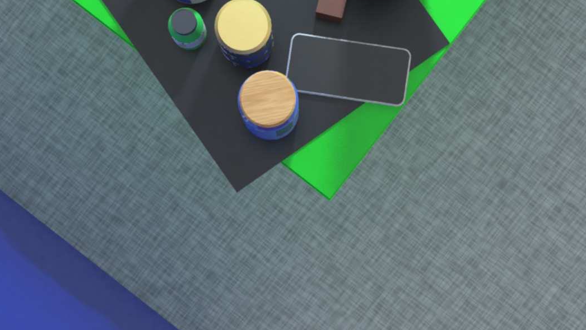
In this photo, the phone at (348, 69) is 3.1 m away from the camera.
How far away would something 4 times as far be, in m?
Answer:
12.4 m
